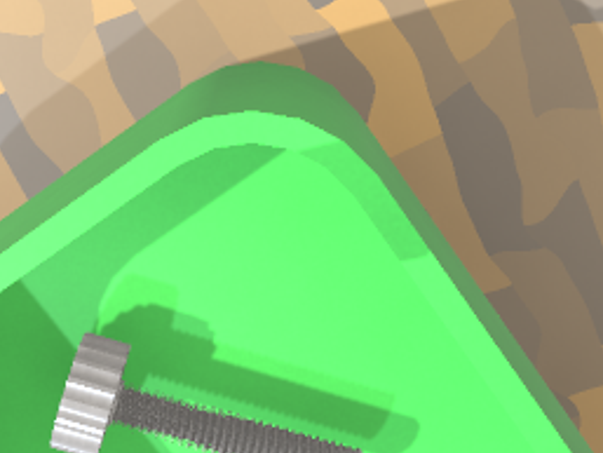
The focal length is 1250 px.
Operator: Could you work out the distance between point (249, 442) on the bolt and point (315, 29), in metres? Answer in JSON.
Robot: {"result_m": 0.066}
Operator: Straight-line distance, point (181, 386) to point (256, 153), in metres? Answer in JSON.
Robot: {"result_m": 0.042}
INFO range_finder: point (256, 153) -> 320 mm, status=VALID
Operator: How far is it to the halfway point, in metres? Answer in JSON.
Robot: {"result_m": 0.16}
